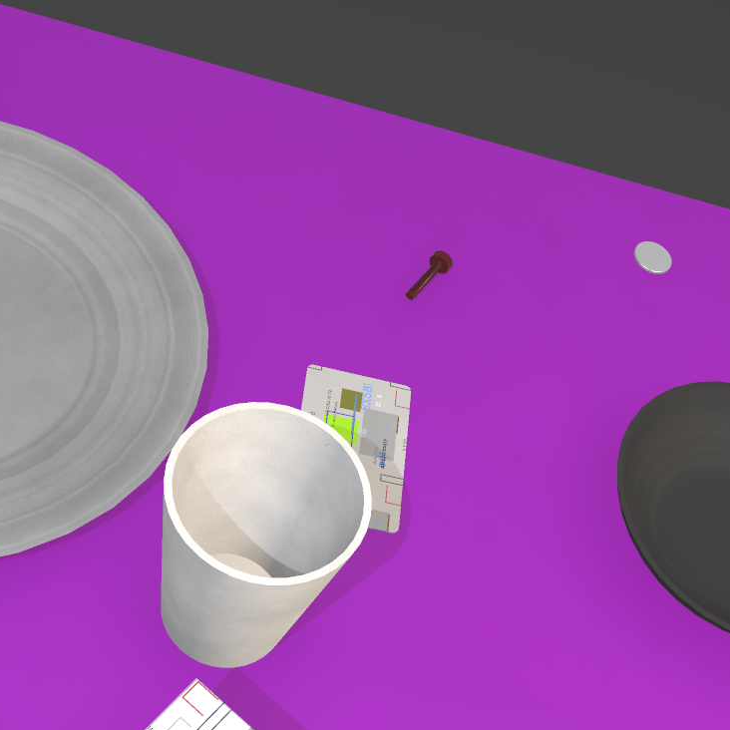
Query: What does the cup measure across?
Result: 0.074 m.
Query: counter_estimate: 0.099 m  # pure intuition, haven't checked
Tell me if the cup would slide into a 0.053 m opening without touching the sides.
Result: No.
